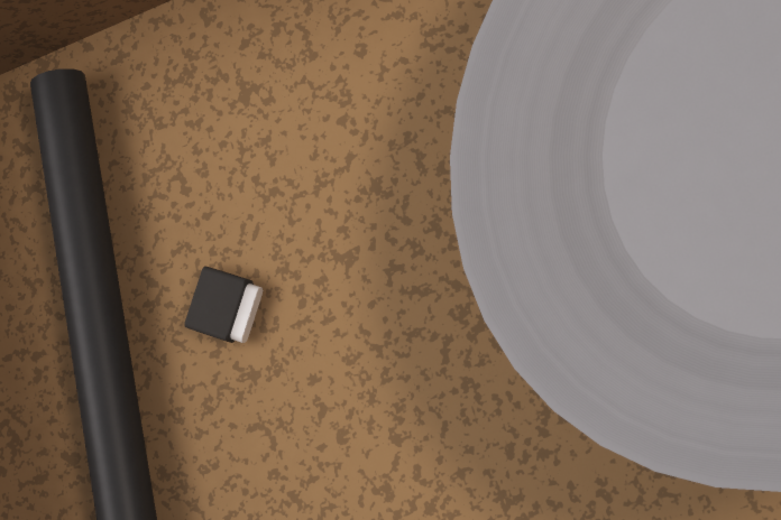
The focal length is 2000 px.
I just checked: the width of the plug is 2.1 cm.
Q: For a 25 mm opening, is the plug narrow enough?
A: yep
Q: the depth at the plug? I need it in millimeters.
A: In camera coordinates, the plug has a depth of 630 mm.
